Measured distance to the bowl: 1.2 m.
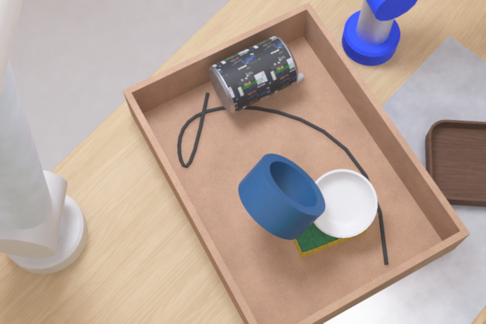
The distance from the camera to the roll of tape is 1.076 m.
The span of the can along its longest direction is 0.158 m.
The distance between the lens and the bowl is 1.2 m.
